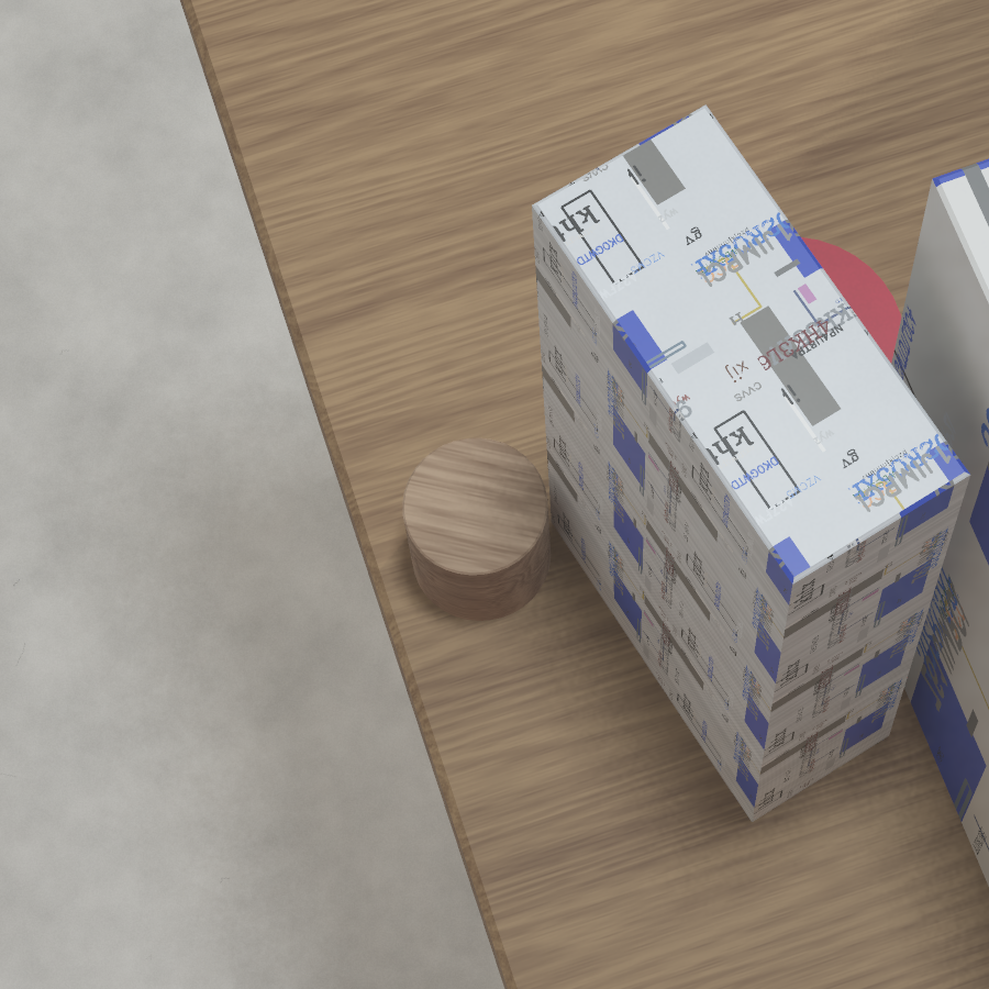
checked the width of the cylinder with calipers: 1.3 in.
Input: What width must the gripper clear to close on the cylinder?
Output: 1.3 in.
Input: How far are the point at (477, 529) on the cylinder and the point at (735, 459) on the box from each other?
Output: About 6.6 in.
